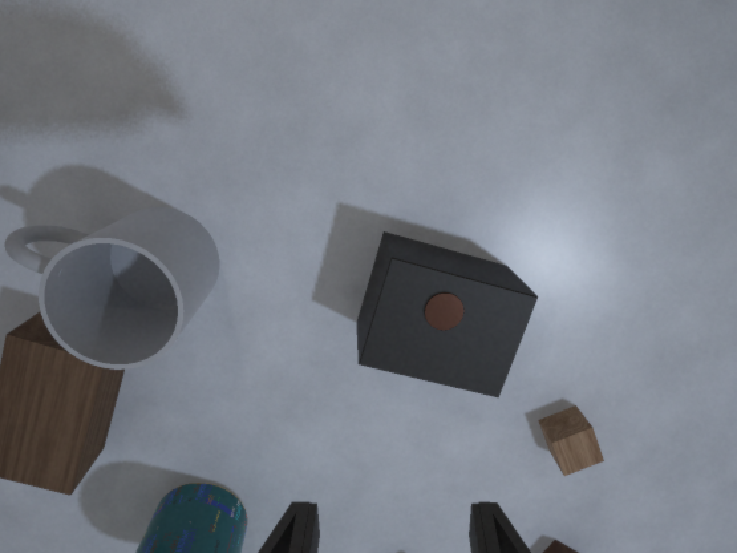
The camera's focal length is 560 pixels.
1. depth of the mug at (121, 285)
around 15.8 inches
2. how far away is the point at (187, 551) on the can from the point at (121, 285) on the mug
around 7.4 inches
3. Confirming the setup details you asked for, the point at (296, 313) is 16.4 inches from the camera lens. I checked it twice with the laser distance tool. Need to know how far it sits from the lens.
16.4 inches
